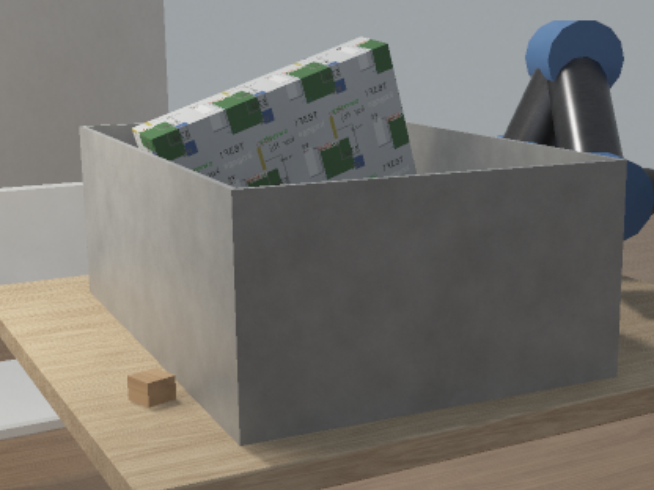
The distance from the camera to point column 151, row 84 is 581.2 centimeters.
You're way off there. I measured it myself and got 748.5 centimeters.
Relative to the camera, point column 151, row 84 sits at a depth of 748.5 centimeters.
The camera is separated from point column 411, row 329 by 125.2 centimeters.
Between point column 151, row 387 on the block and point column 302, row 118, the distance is 47.4 centimeters.
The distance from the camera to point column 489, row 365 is 130.7 centimeters.
